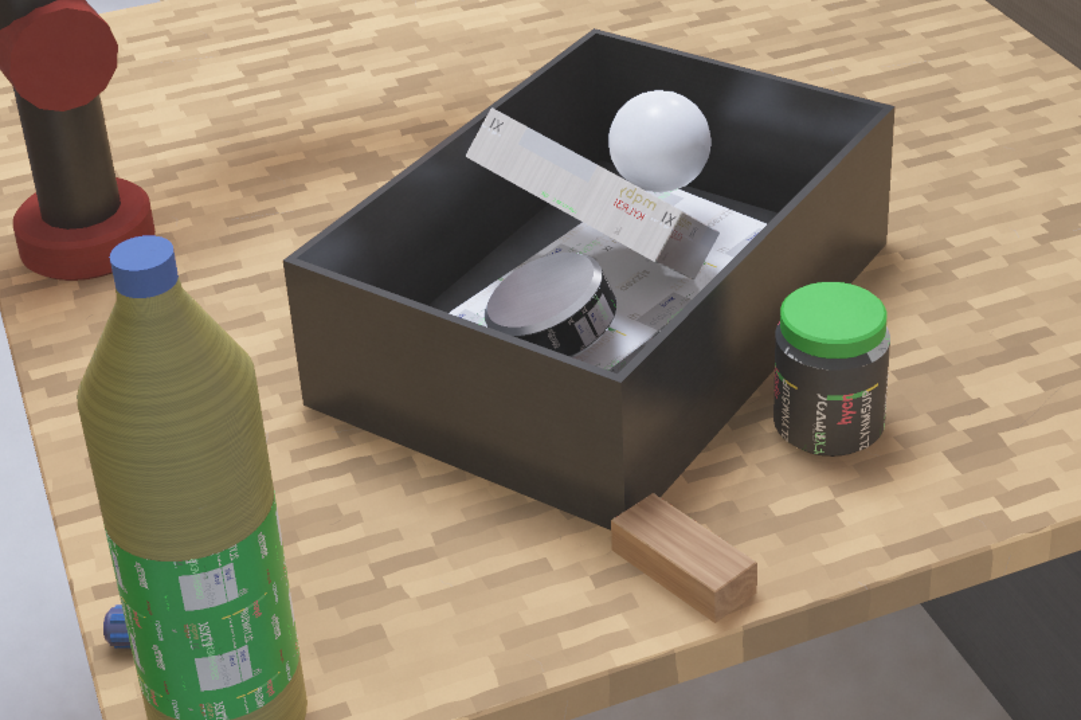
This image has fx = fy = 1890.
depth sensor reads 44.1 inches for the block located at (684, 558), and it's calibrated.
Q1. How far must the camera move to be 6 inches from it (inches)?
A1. 38.1 inches

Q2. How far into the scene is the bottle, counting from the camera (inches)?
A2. 36.6 inches

